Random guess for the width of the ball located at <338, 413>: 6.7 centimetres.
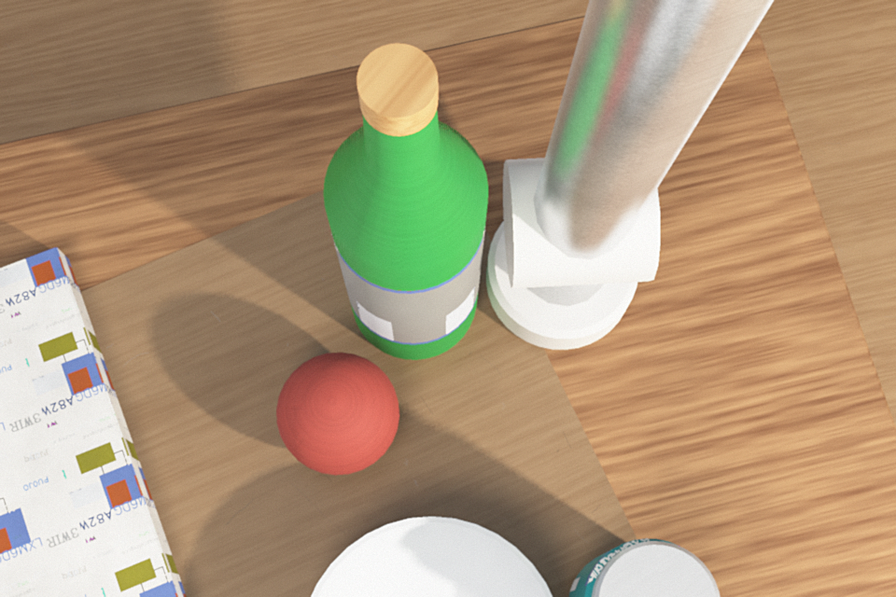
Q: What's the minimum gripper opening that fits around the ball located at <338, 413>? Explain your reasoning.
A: Depth ~ 67.1 cm
Endpoints: (276, 413), (399, 413)
Size in pixels = 399 - 276 = 123 px
Focal length ~ 1220 px
Physical size = depth * size in pixels / focal length = 67.1 * 123 / 1220 = 6.8 cm
